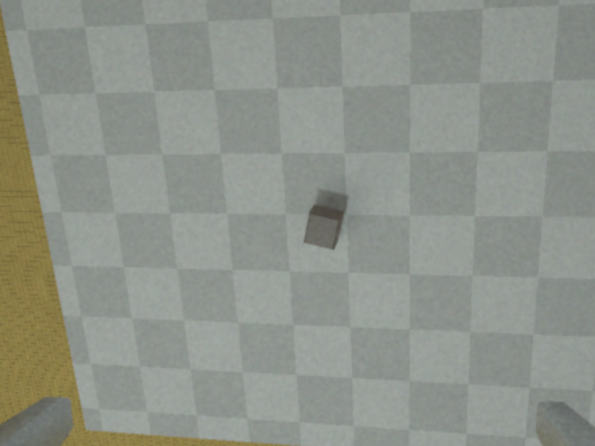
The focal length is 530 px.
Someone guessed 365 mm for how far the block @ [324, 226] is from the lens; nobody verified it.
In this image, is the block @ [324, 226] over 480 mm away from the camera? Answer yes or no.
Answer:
No.
